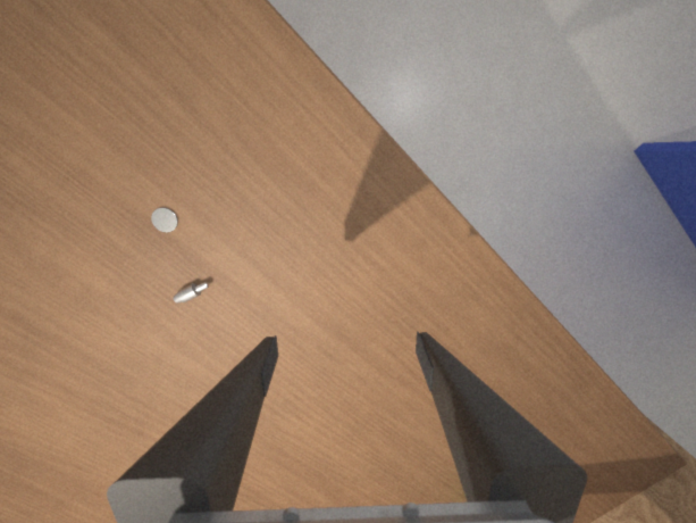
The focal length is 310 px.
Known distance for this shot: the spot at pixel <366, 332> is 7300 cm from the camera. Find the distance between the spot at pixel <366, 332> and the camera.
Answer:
That 7300 cm doesn't fit this picture. I'd estimate 29.4 cm.
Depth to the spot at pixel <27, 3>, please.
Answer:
20.3 cm
